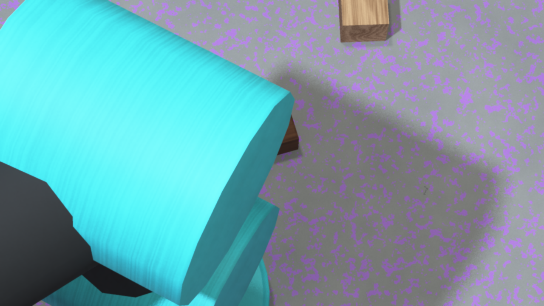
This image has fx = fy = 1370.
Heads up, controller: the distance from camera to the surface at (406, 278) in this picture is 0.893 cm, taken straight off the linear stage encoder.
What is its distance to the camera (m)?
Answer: 0.893 cm can't be right. It looks like about 0.893 m.
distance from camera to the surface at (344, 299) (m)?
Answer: It's 0.889 m away.
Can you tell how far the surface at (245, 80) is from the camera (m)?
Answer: The surface at (245, 80) sits about 0.559 m away.
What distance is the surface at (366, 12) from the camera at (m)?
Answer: 0.914 m.
